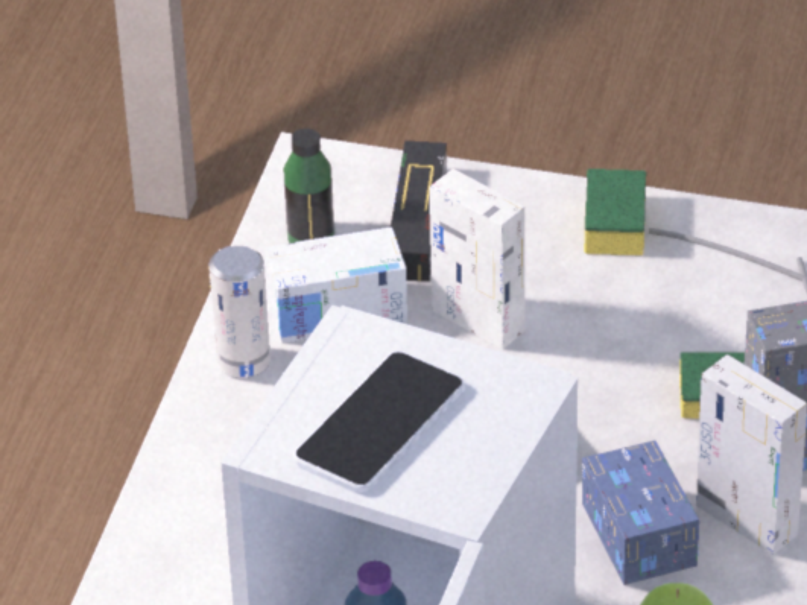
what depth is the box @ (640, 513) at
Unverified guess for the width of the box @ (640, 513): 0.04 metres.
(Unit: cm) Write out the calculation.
Real size: about 9.0 cm
Edges: (597, 534), (681, 491)
Apparent size = sqrt((681 - 597)^2 + (534 - 491)^2) = 94 px
Focal length: about 3520 px
Distance from the camera = focal length * real size / apparent size = 3520 * 9.0 / 94 = 337.0 cm
